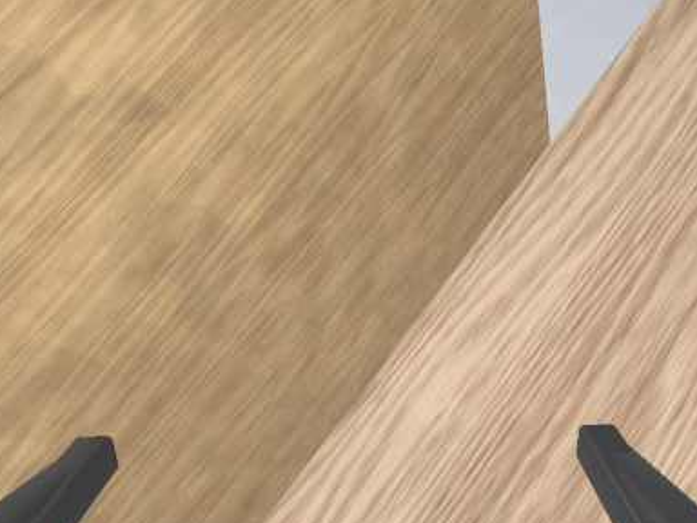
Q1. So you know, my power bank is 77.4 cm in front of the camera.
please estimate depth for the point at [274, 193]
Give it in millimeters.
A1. 674 mm

